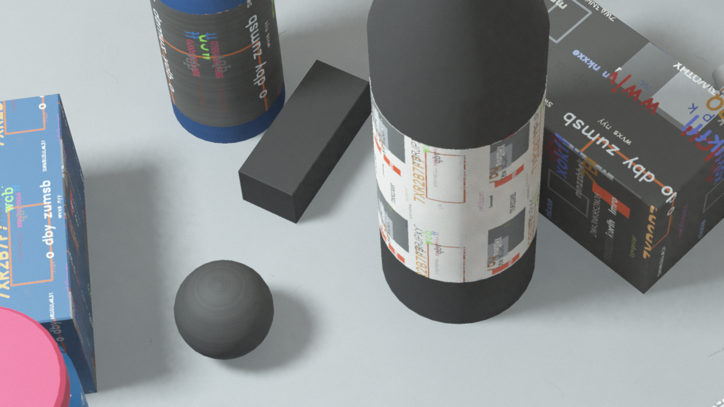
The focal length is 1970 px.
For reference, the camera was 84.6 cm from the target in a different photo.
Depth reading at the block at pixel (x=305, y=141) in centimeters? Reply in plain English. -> The distance from the camera to the block at pixel (x=305, y=141) is 98.2 cm.
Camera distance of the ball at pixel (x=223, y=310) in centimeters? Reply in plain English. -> The range from the camera to the ball at pixel (x=223, y=310) is 91.1 cm.
